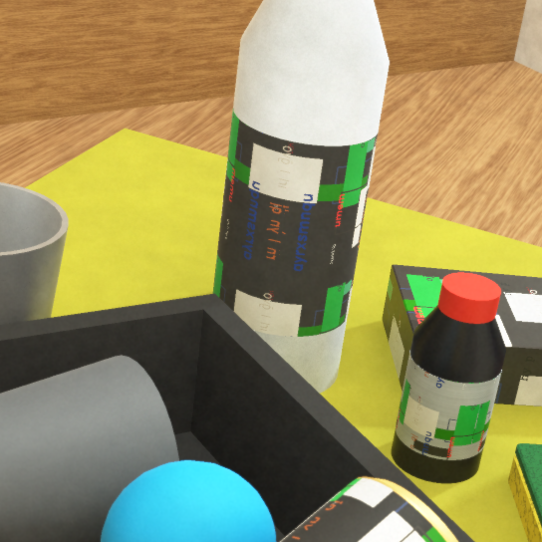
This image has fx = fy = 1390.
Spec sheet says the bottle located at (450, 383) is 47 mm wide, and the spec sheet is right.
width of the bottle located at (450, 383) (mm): 47
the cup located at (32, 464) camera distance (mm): 557
